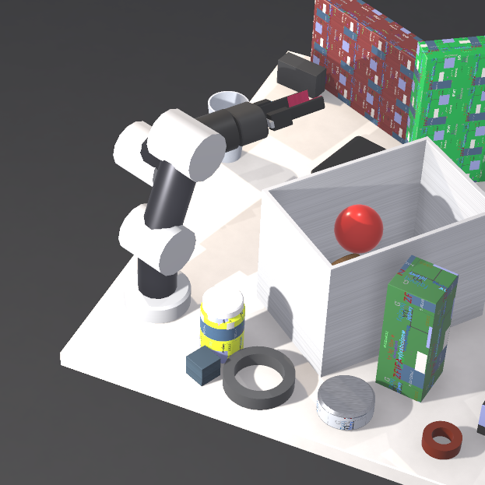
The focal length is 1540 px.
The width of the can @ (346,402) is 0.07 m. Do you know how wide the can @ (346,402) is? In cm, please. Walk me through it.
True size: about 7.0 cm (as stated)
So the width is 7.0 cm.
